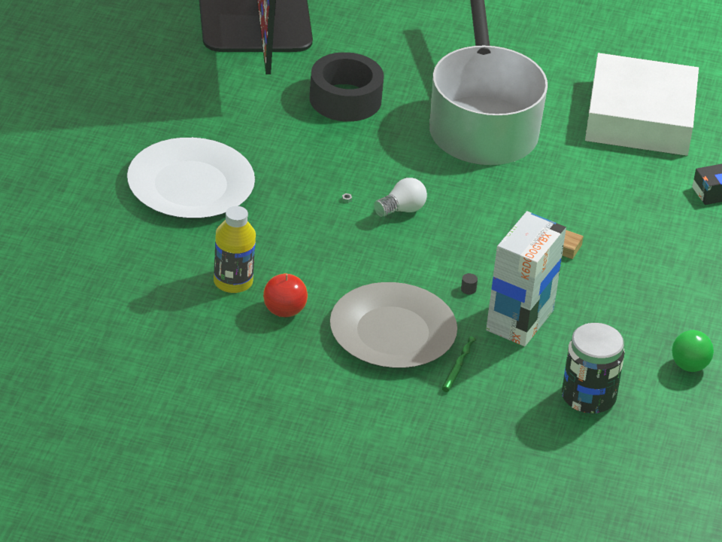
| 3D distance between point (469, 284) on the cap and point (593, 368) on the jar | 29 cm. |
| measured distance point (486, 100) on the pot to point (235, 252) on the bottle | 60 cm. |
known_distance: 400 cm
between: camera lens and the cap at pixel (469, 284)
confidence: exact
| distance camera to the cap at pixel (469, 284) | 400 cm. |
